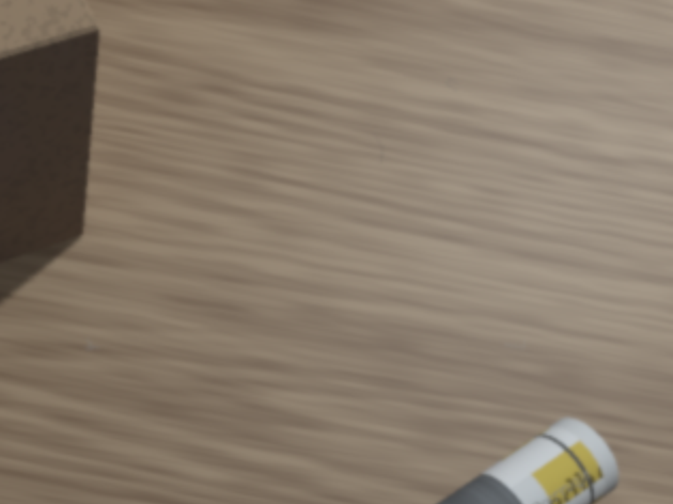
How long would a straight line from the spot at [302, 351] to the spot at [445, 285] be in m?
0.045m
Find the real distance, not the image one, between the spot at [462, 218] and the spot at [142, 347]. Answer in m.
0.097m
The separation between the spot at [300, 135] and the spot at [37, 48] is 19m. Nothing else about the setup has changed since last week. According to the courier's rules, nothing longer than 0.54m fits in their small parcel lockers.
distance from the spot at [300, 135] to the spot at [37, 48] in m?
19m can't be right. It looks like about 0.119m.
